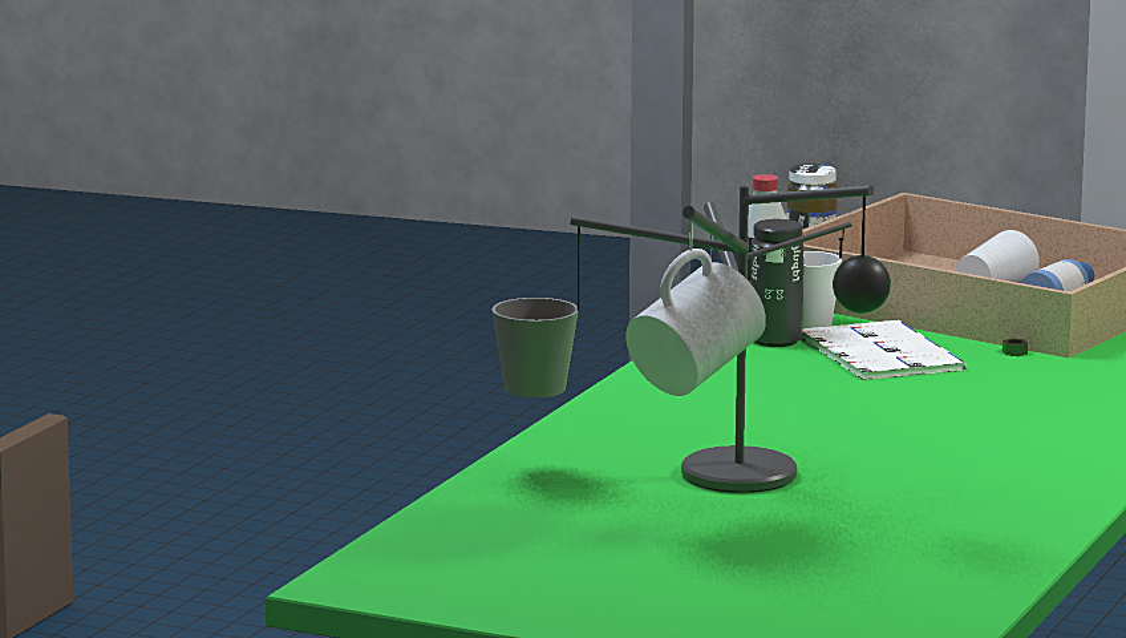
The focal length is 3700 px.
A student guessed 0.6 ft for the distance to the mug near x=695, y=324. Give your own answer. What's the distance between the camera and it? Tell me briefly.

Maybe 11.7 ft.

